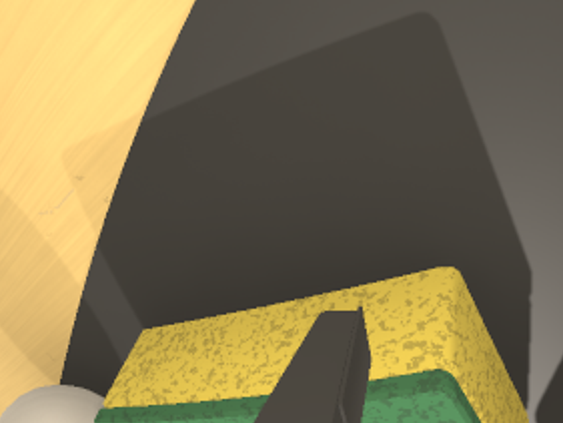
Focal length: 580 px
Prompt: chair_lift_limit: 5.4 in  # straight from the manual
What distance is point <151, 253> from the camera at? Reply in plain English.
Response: It's roughly 6.7 in from the lens.

